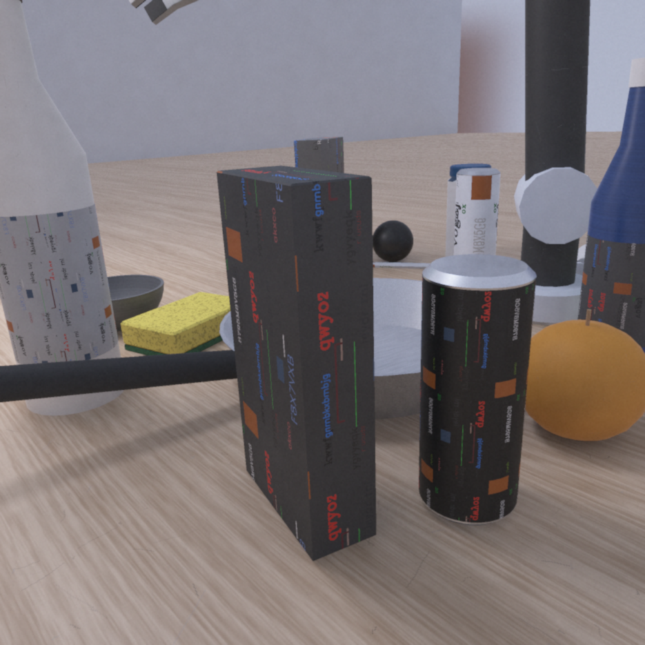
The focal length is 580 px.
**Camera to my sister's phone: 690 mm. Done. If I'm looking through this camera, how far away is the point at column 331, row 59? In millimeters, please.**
4475 mm

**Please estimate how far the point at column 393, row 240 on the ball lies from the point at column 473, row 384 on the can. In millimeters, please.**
557 mm

